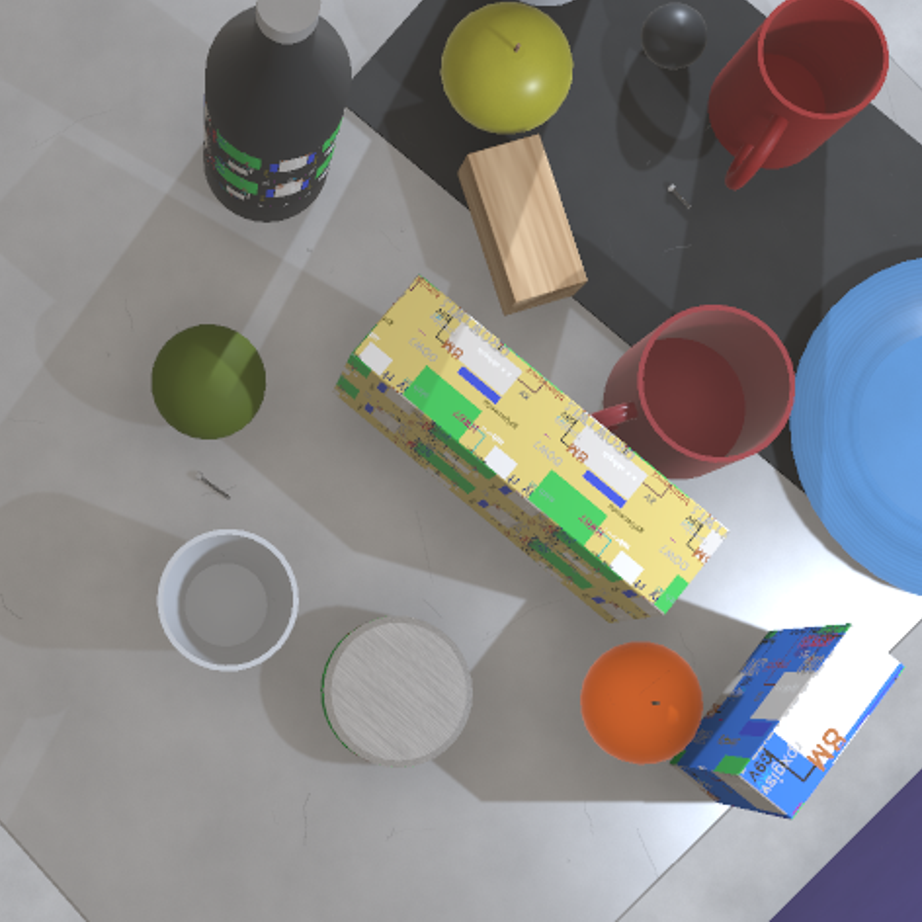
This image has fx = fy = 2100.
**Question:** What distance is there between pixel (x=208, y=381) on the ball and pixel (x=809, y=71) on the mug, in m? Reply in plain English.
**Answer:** Looks like 0.425 metres.

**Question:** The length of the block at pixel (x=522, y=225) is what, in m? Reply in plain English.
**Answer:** 0.095 metres end to end.

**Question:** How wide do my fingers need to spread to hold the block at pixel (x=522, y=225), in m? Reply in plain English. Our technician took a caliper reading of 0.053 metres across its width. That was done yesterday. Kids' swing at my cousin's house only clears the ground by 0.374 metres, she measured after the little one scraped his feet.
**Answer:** 0.053 metres wide.

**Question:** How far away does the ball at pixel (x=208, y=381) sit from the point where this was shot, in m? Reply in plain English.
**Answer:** The depth is 1.177 metres.

